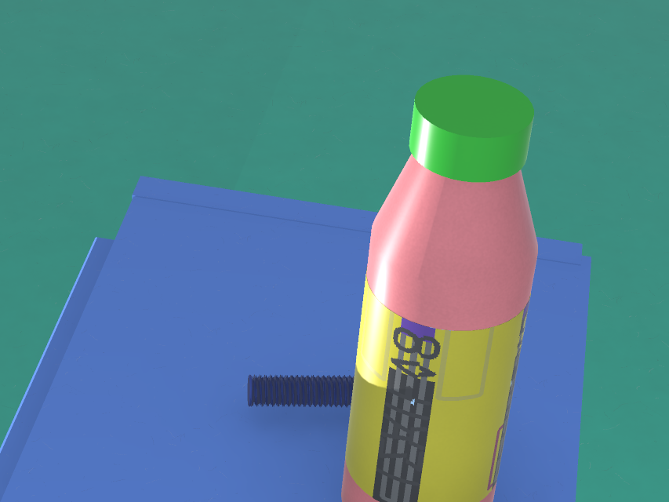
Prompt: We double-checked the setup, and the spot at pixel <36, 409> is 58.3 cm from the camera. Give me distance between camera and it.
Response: 58.3 cm

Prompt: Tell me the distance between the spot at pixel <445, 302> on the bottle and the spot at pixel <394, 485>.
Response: 6.6 cm

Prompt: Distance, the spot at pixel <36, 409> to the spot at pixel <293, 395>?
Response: 8.4 cm

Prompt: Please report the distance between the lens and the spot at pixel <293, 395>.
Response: 56 cm

